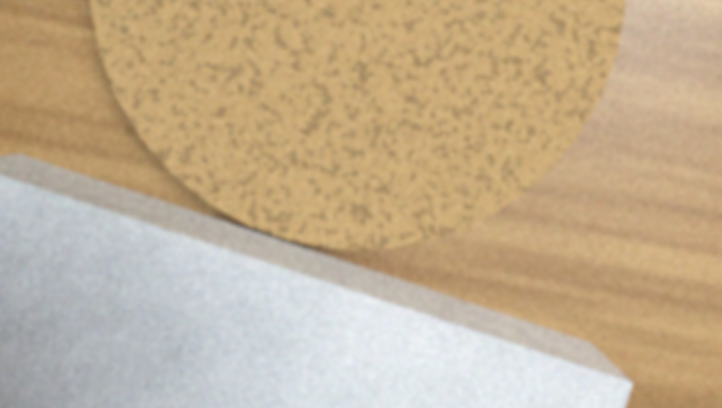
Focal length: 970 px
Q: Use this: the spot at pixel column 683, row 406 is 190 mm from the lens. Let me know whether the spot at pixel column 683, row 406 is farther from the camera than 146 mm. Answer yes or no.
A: Yes.
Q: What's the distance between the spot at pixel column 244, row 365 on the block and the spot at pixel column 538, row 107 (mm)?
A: 71
